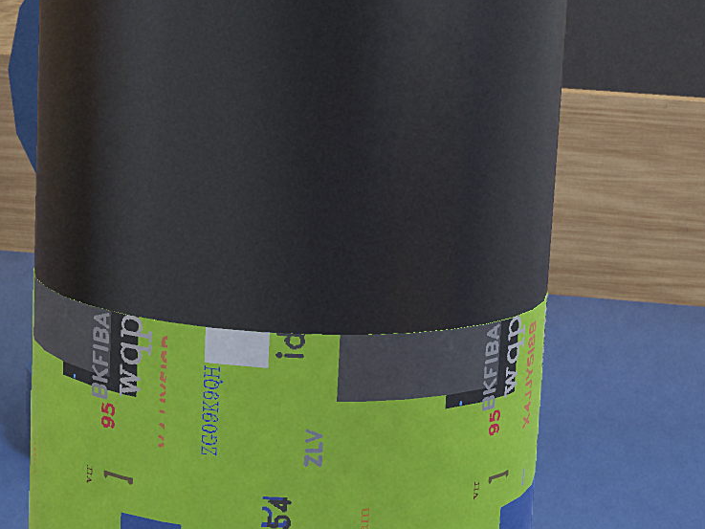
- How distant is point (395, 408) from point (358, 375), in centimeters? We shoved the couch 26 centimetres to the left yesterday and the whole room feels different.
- 0.9 centimetres
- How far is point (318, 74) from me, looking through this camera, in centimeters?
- 31.7 centimetres
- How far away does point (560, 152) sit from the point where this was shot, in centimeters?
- 111.3 centimetres
